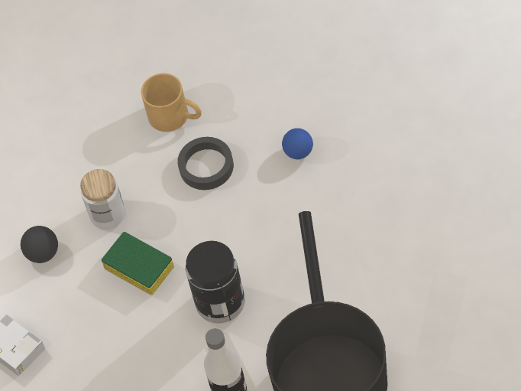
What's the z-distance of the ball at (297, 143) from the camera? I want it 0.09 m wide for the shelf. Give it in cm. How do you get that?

Real size ~ 5.5 cm
Opposite edges: (282, 143), (312, 143)
Size in the image = 312 - 282 = 30 px
Focal length ~ 2000 px
Distance = focal length * real size / size in the image = 2000 * 5.5 / 30 = 366.7 cm
